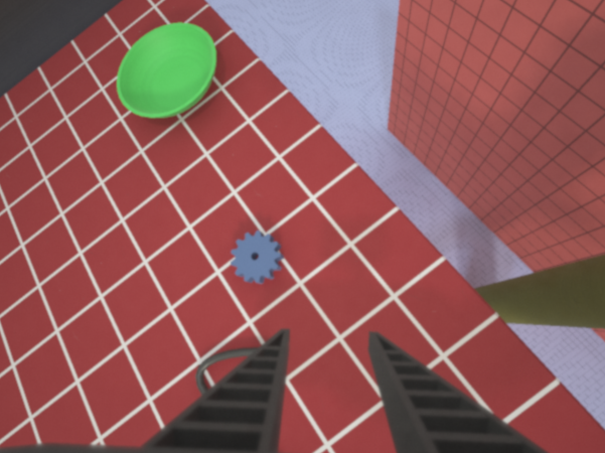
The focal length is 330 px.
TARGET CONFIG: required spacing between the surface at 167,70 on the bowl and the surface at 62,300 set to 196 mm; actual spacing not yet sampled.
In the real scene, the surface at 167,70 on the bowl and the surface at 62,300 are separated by 226 mm, point to point.
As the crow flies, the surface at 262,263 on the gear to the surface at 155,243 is 100 mm.
